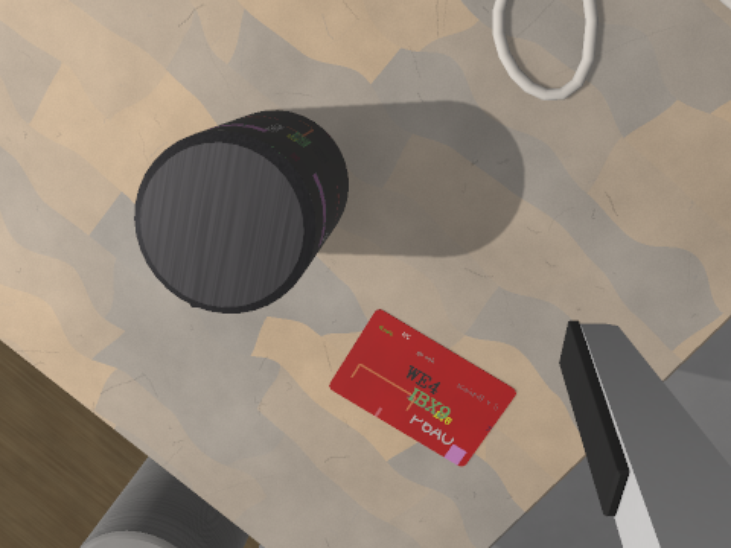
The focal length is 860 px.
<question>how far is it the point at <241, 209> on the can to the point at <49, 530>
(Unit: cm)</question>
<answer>65.8 cm</answer>
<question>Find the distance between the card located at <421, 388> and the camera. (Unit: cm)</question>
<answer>46.1 cm</answer>
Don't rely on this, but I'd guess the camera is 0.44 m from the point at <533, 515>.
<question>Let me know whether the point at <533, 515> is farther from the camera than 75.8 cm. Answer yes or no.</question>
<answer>Yes</answer>
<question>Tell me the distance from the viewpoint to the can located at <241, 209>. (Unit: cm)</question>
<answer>33.2 cm</answer>
